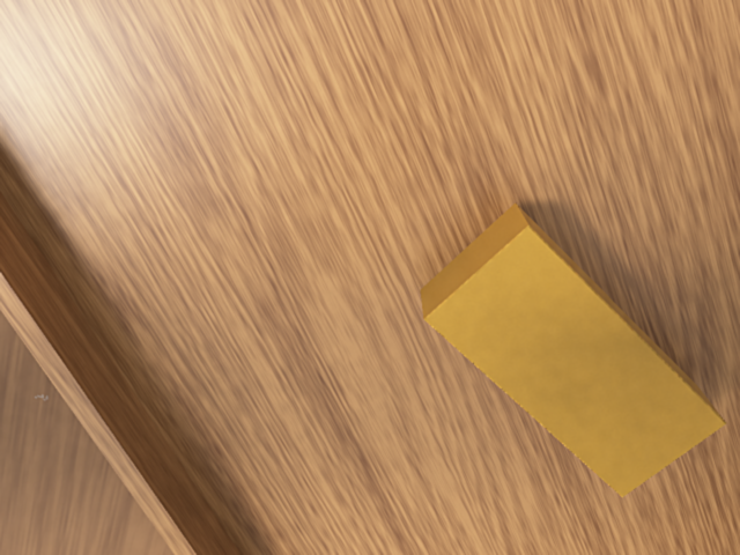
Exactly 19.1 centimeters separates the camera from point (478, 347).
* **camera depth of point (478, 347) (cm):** 19.1
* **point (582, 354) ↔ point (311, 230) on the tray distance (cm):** 8.3
